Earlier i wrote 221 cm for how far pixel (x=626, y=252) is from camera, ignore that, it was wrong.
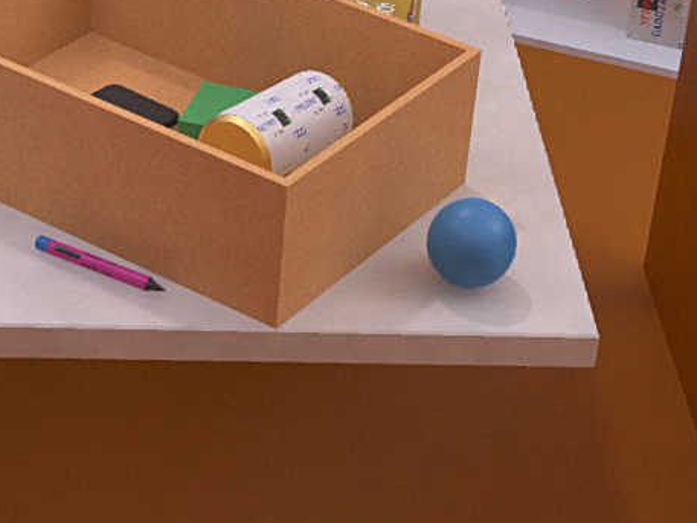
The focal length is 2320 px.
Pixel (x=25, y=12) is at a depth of 190 cm.
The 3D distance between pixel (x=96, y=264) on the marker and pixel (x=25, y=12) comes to 31 cm.
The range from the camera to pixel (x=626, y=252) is 296 cm.
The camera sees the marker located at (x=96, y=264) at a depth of 168 cm.
